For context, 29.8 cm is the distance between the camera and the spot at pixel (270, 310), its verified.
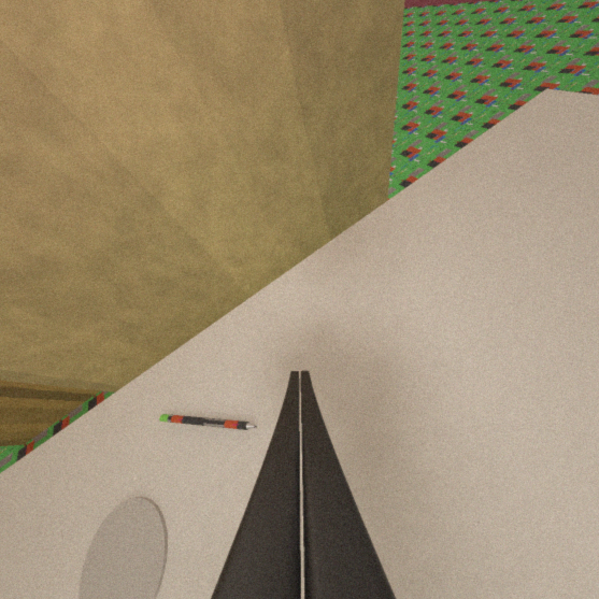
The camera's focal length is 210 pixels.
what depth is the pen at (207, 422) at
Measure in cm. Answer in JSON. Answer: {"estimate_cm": 24}
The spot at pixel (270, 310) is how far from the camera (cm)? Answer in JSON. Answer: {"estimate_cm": 29.8}
